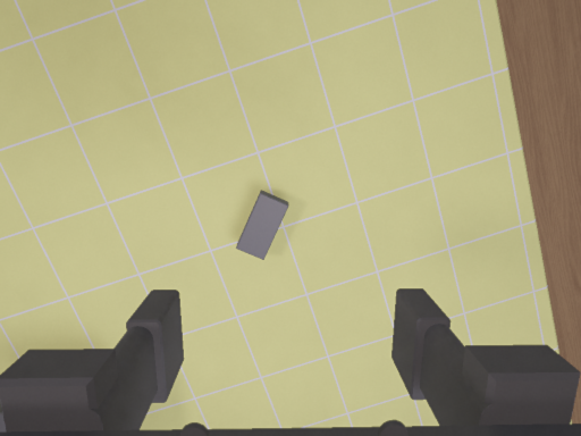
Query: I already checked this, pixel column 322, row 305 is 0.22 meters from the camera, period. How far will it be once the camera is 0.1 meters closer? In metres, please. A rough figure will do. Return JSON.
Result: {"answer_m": 0.12}
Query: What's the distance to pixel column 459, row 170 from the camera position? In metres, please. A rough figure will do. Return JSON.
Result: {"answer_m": 0.21}
